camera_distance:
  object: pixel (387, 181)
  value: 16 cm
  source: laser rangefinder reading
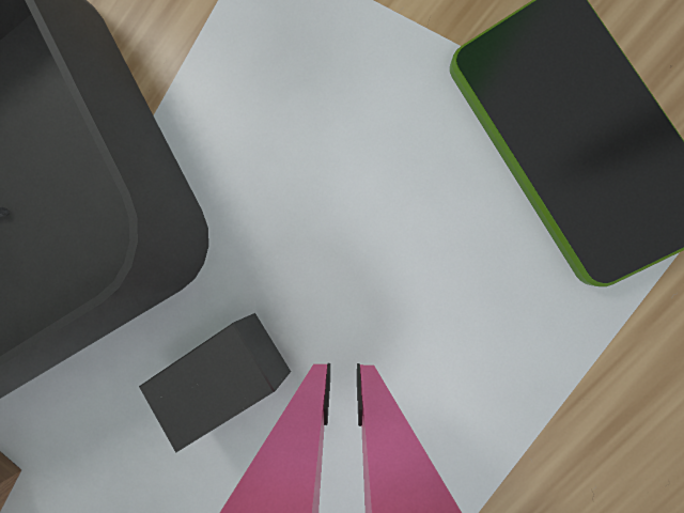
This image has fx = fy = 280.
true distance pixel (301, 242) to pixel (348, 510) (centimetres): 16
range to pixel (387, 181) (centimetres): 16
